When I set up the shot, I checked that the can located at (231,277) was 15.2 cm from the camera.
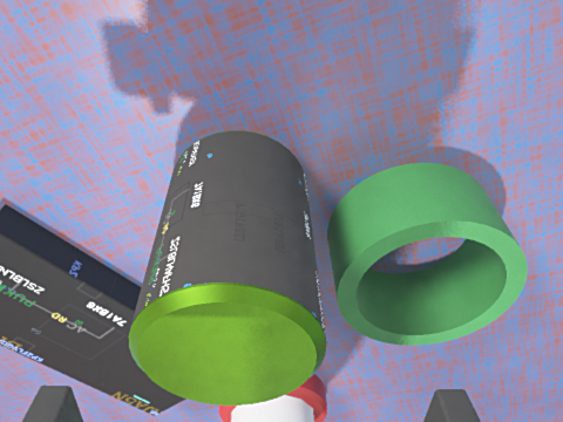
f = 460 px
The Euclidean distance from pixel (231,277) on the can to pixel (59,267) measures 15.7 cm.
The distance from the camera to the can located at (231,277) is 15.2 cm.
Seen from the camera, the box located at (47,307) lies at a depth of 28.2 cm.
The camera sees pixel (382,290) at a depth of 28.9 cm.
